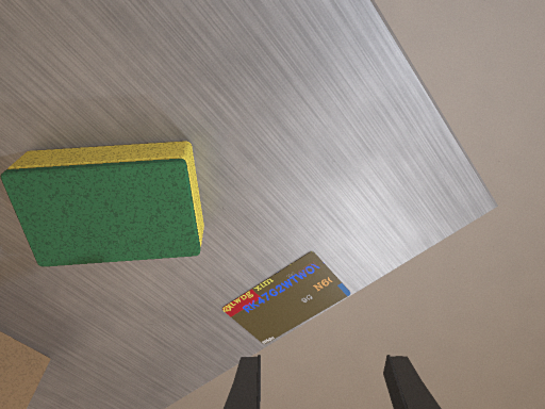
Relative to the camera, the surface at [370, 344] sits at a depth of 175.6 centimeters.
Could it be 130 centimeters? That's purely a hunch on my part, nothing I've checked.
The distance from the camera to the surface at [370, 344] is 175.6 centimeters.
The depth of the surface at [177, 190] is 22.4 centimeters.
